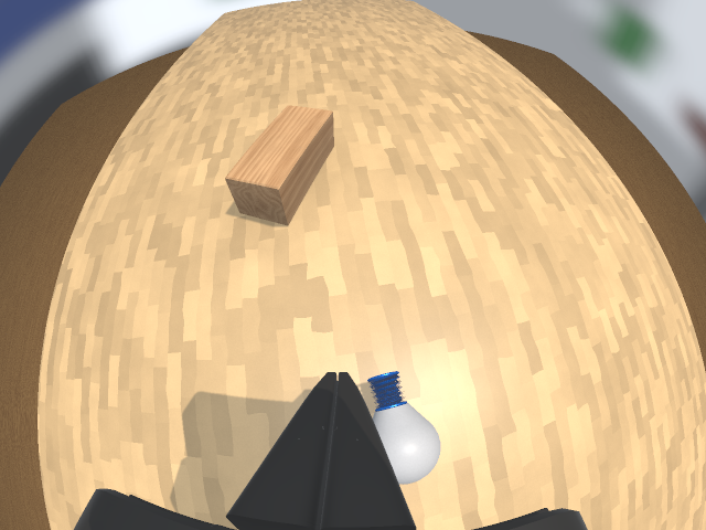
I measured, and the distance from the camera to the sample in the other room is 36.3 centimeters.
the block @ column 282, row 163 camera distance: 17.9 centimeters
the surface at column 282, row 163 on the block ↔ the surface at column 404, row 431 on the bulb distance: 16.9 centimeters
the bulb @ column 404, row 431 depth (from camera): 11 centimeters
